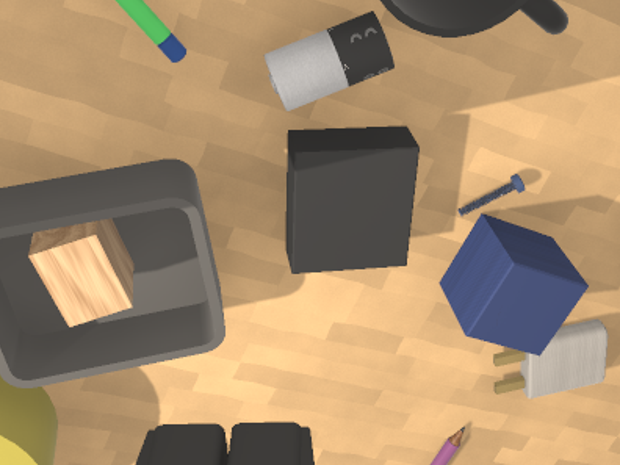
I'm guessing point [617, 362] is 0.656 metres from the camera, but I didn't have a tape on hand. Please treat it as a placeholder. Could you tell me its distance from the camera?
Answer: approx. 0.503 metres
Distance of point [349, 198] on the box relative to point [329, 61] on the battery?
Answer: approx. 0.067 metres
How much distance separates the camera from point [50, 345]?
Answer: approx. 0.411 metres
